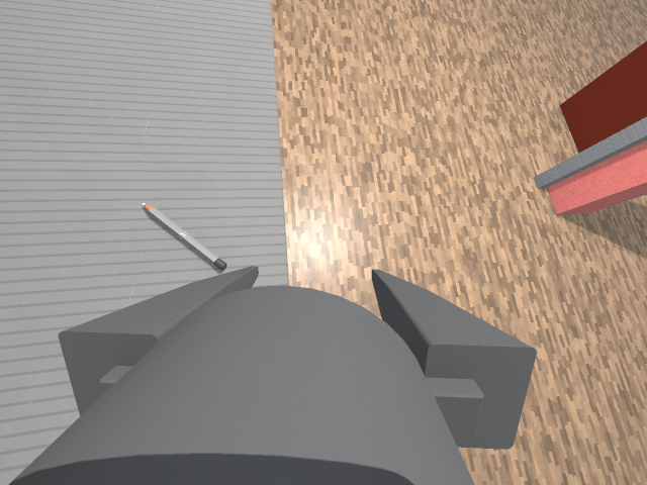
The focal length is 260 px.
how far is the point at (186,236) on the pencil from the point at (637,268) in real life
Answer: 205 cm.
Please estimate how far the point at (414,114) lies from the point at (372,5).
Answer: 77 cm.
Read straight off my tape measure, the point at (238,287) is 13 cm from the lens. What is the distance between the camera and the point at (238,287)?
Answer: 13 cm.
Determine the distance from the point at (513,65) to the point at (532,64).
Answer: 16 cm.
